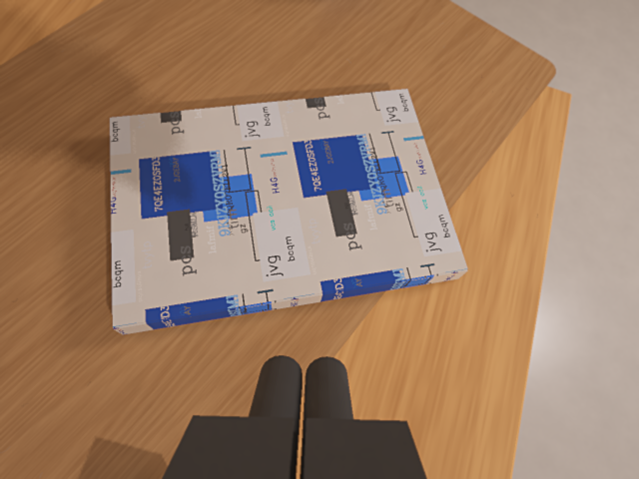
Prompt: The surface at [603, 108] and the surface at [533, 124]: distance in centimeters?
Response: 147.4 centimetres

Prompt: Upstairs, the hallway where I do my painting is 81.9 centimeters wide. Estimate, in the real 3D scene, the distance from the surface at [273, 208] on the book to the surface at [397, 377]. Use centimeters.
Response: 13.3 centimetres

